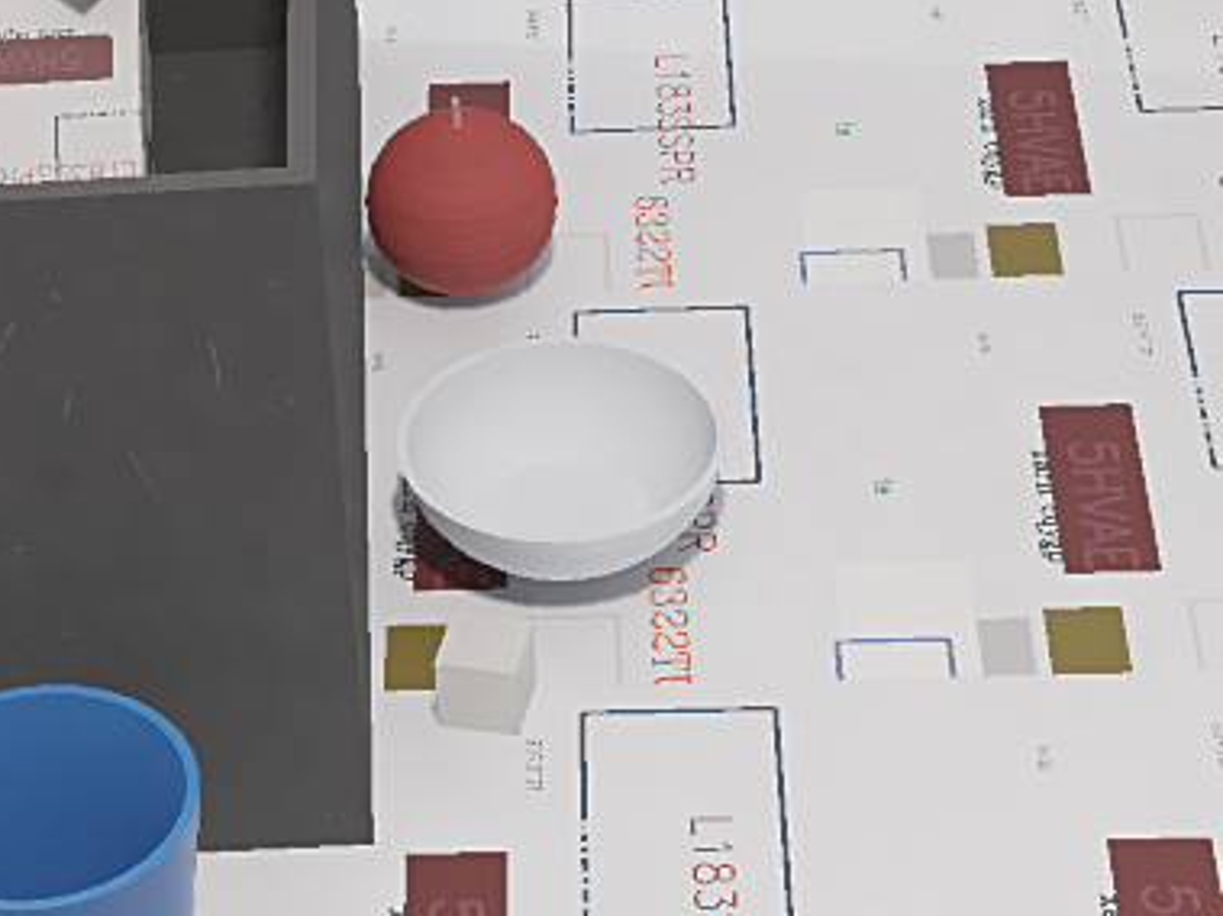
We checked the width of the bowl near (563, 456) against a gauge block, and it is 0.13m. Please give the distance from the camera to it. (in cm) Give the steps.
Real size = 13.0 cm (as stated)
Opposite edges: (398, 458), (721, 458)
Size in the image = 721 − 398 = 323 px
Focal length ≈ 4390 px
Distance = focal length × real size ÷ size in the image = 4390 × 13.0 ÷ 323 = 176.7 cm
